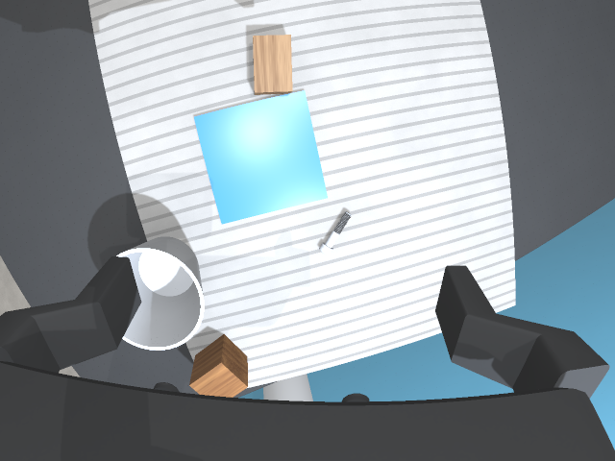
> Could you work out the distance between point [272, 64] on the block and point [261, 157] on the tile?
84mm
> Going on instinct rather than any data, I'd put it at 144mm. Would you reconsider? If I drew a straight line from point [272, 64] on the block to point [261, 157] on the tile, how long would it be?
84mm
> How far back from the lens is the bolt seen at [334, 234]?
379mm
